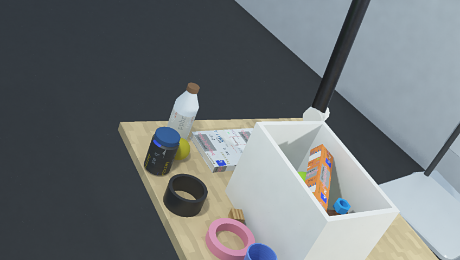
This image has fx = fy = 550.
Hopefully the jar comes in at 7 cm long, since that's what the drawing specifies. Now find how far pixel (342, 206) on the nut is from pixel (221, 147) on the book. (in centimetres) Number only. 39
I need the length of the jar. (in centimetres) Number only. 12
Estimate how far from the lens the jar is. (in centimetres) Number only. 127
